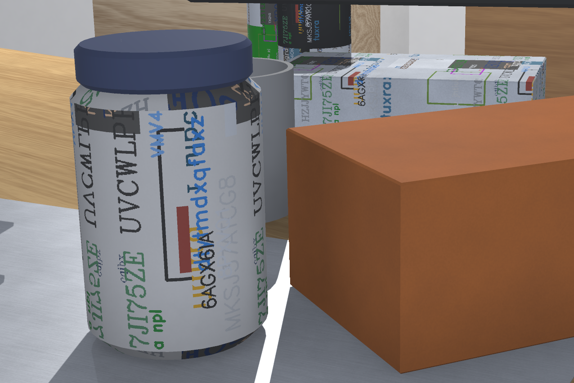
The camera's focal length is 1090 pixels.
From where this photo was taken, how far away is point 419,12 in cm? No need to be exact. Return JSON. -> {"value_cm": 397}
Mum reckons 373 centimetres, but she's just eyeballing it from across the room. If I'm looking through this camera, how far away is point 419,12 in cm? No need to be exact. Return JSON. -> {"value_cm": 397}
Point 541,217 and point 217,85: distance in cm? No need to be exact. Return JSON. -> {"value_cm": 13}
